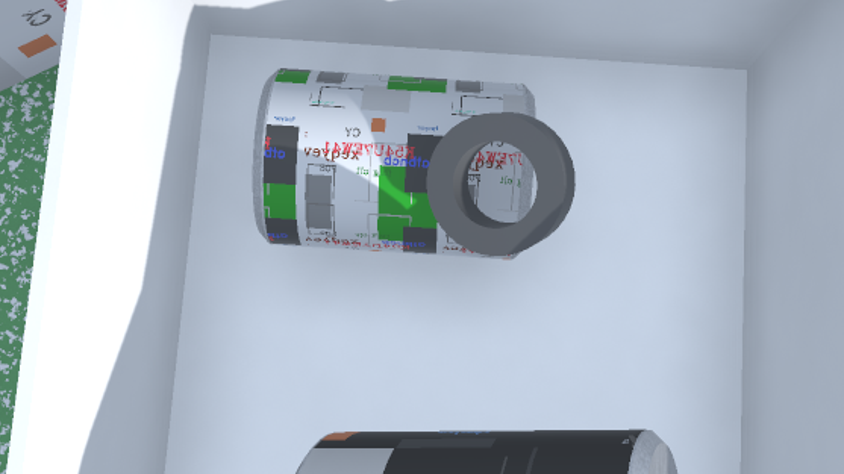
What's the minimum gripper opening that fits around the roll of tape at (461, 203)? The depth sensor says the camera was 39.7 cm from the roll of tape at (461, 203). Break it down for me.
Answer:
Distance ≈ 39.7 cm (as stated)
Opposite edges: (428, 183), (575, 183)
Span in pixels = 575 − 428 = 147 px
Focal length ≈ 1080 px
Actual span = distance × span in pixels / focal length = 39.7 × 147 / 1080 = 5.4 cm
